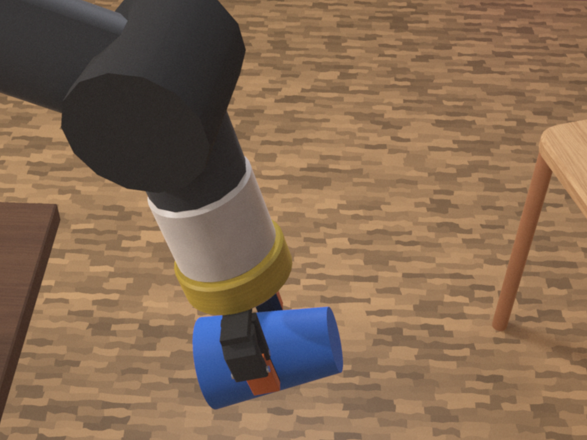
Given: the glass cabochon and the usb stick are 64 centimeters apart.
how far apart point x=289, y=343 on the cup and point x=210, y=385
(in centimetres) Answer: ~6.5 cm
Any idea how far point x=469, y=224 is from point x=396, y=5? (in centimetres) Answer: ~82.5 cm
